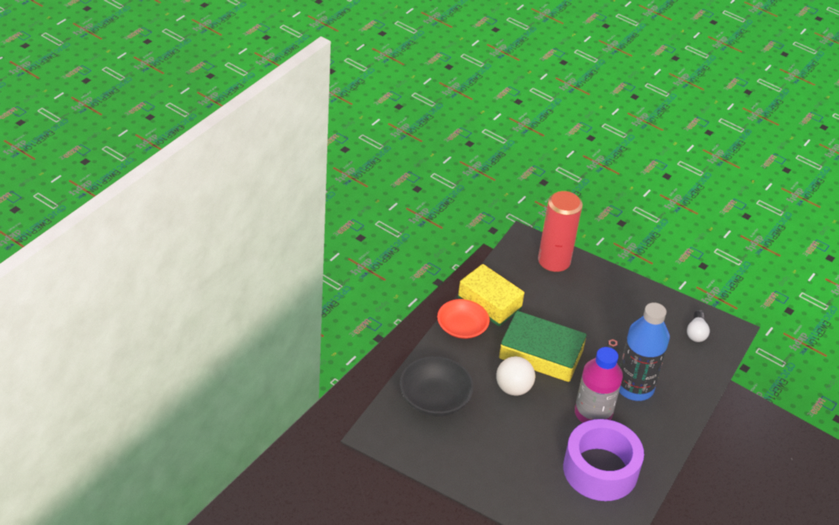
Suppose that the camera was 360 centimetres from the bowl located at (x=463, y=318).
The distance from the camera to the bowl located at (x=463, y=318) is 360 centimetres.
